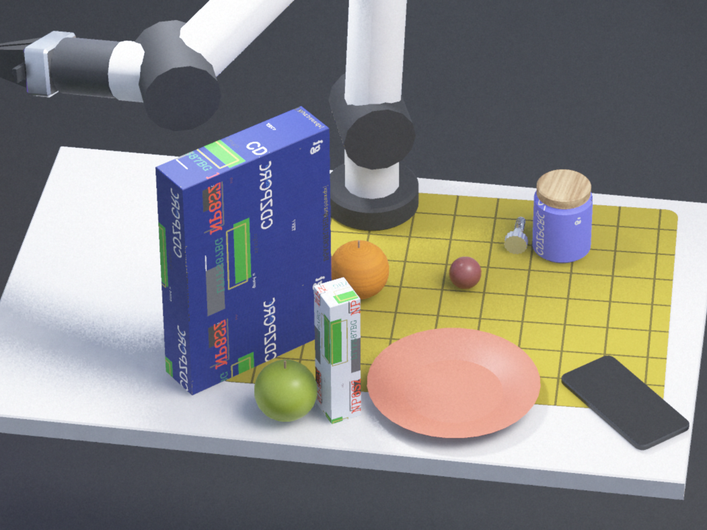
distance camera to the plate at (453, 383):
3.99 m
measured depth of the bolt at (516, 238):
4.18 m
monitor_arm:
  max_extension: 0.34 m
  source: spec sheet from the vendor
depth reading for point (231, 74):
5.76 m
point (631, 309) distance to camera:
4.11 m
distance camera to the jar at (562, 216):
4.13 m
